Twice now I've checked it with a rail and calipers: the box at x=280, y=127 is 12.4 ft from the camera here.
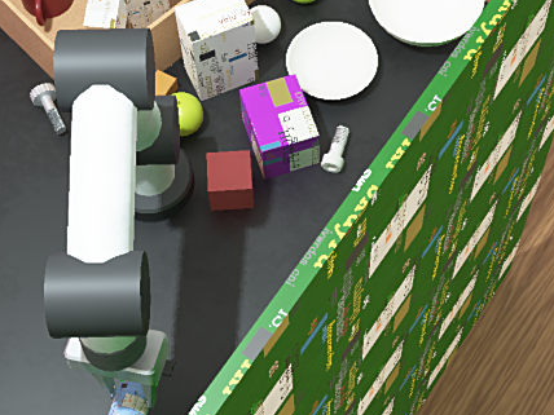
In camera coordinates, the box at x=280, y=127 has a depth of 12.4 ft.
